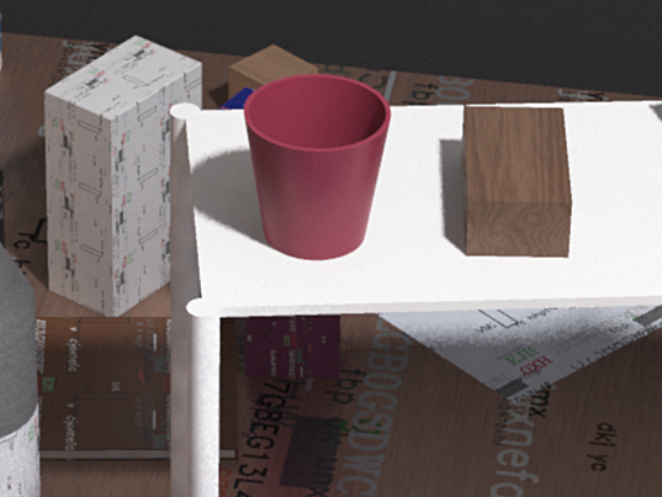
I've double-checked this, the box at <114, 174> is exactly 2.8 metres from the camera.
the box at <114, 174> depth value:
2.8 metres
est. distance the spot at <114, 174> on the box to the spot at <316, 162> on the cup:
0.54 metres
